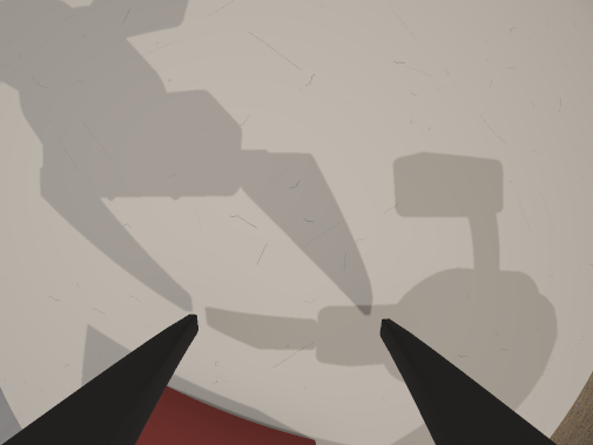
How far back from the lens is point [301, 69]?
That's 0.117 meters.

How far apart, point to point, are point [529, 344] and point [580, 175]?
About 0.123 meters apart.

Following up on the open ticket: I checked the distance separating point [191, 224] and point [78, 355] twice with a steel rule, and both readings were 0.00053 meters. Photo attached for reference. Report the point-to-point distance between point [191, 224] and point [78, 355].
That 0.00053 meters doesn't fit this picture. I'd estimate 0.131 meters.

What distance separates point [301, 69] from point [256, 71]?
I get 0.02 meters.

